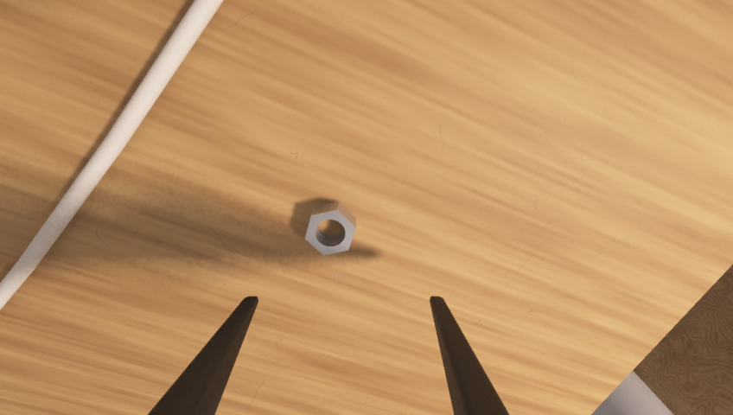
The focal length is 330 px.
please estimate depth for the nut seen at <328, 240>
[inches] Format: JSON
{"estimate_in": 5.7}

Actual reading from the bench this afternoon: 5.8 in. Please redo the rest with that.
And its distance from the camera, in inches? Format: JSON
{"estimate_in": 5.8}

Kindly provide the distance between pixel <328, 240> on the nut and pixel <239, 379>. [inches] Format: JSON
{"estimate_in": 4.1}

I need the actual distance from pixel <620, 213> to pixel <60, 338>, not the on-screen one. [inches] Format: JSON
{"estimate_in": 11.2}

